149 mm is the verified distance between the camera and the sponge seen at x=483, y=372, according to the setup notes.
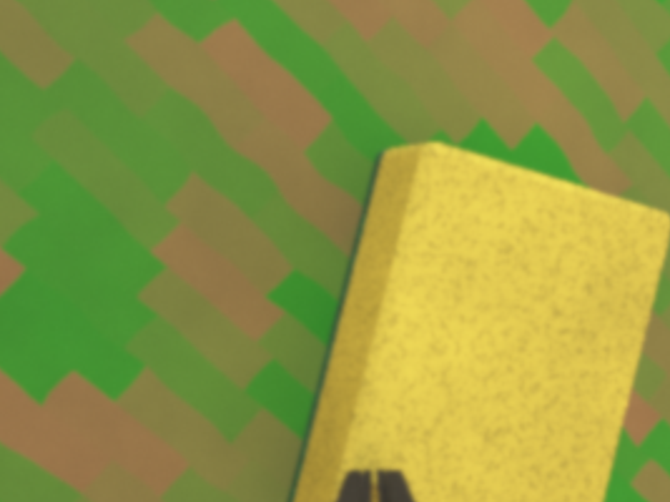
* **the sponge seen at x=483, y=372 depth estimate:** 149 mm
